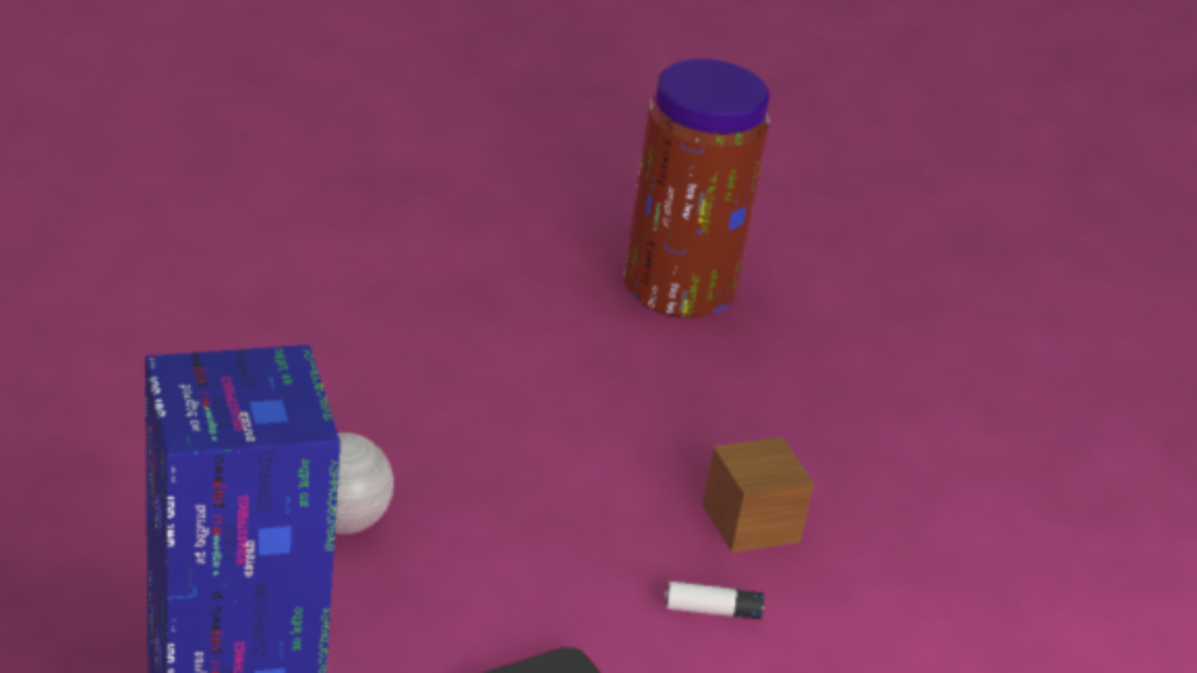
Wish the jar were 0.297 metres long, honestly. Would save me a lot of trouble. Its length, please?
~0.156 metres
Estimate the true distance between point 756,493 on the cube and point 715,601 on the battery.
~0.067 metres
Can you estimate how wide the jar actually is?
~0.071 metres
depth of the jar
~1.304 metres
